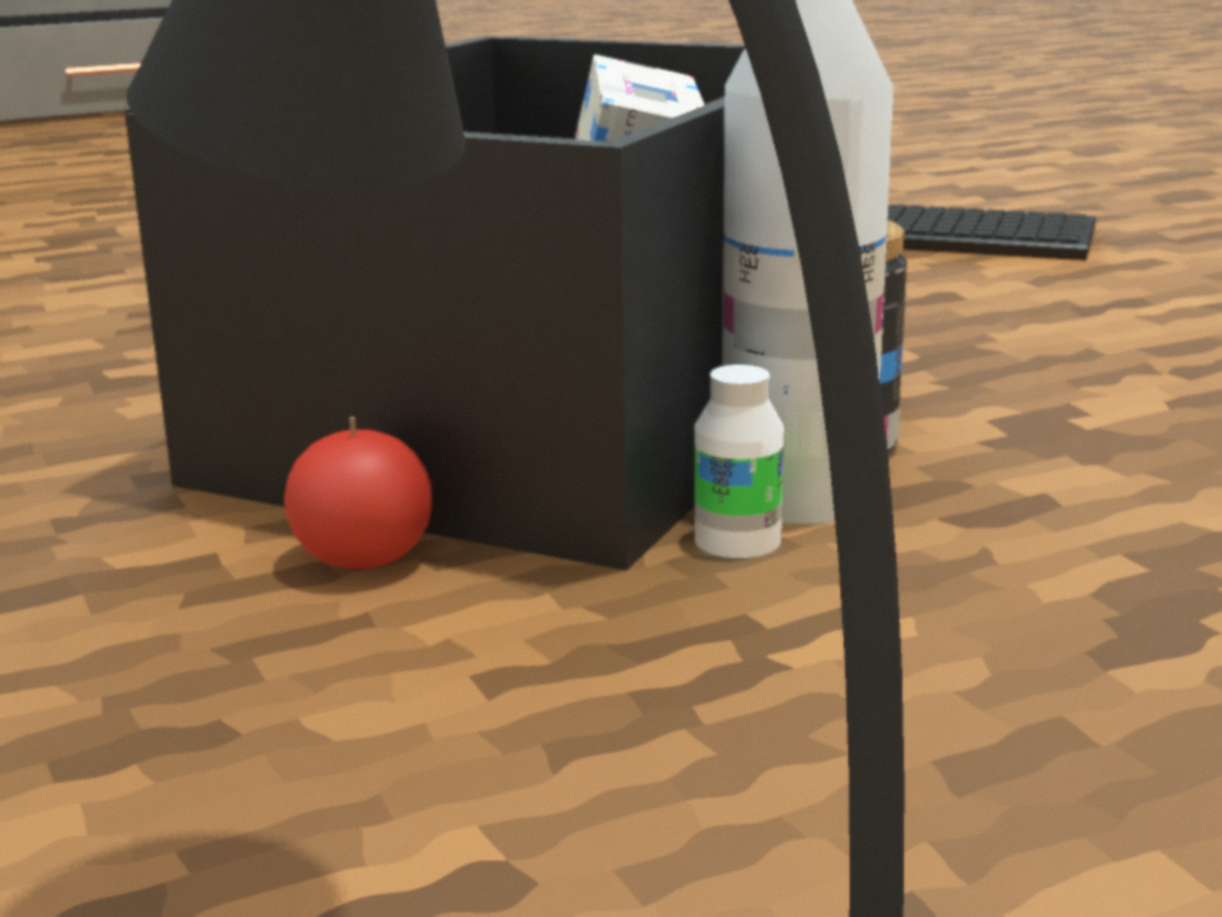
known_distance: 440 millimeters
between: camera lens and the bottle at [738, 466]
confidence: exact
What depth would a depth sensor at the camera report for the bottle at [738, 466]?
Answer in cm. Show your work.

Distance: about 44.0 cm (from the question)
So the depth is 44.0 cm.
